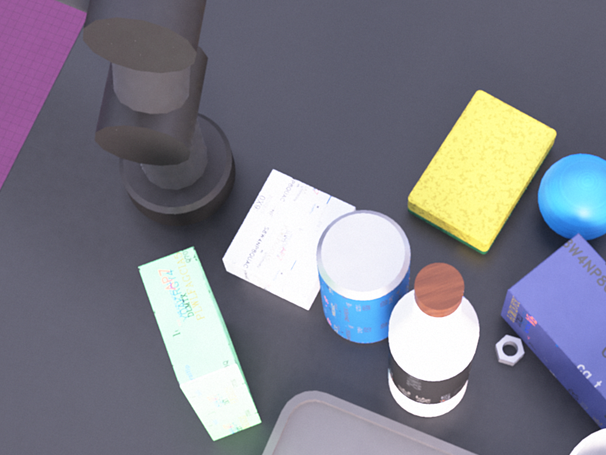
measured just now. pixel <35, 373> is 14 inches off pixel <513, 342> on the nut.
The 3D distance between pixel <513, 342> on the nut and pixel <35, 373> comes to 14 inches.
